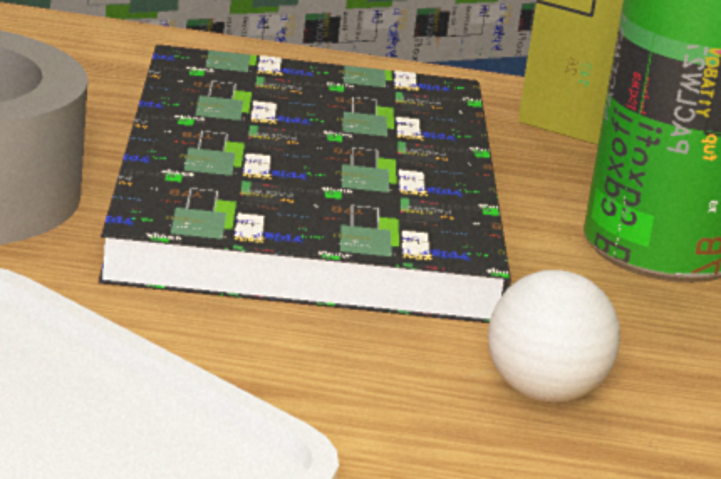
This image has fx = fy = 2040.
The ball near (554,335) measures 4 centimetres across.
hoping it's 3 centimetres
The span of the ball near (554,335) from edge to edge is 4 centimetres.
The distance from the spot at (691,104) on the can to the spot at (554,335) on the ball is 14 centimetres.
